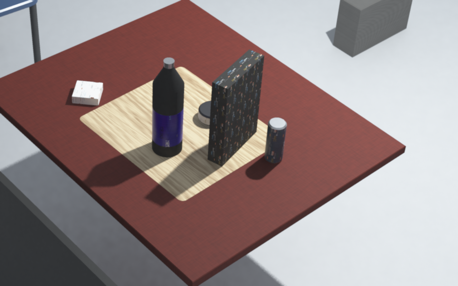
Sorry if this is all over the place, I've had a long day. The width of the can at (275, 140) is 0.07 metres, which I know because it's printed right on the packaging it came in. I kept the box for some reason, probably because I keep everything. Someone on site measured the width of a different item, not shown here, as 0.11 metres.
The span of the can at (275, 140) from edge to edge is 0.07 metres.
